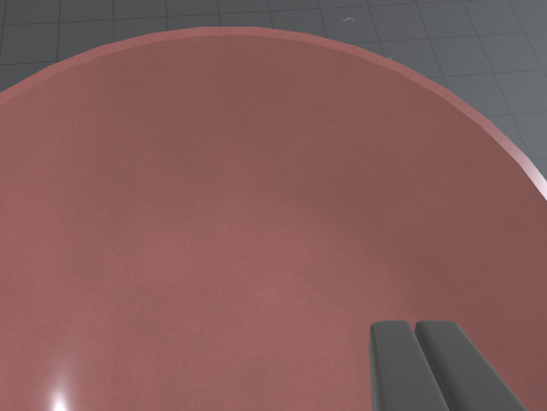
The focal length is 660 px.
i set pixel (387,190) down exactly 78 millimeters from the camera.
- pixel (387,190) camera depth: 78 millimeters
